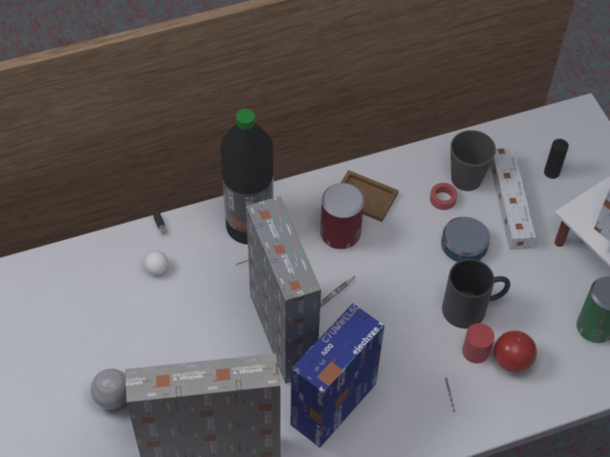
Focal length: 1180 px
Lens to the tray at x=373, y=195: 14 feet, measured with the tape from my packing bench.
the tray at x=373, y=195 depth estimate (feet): 14
